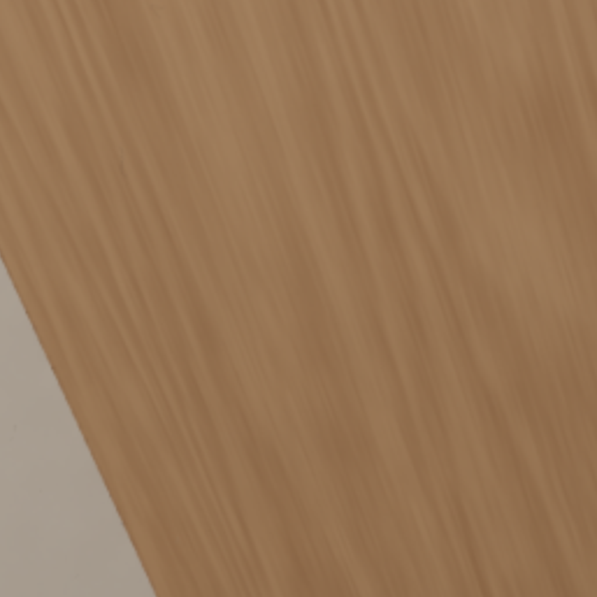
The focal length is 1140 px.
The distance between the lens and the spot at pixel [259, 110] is 27cm.
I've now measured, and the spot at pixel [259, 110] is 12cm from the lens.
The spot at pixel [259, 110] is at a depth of 12cm.
